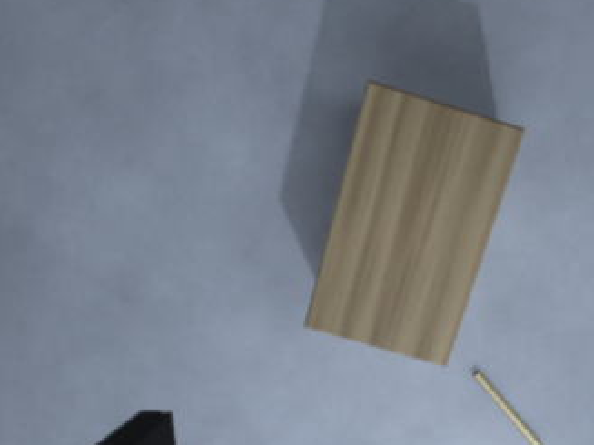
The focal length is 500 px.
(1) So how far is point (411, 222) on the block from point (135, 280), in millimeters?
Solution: About 147 millimetres apart.
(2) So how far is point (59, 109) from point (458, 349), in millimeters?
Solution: I get 216 millimetres.
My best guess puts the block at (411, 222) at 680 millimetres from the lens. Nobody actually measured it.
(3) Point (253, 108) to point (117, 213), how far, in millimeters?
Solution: I'd say 83 millimetres.
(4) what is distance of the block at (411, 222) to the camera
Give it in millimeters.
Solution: I'd say 186 millimetres.
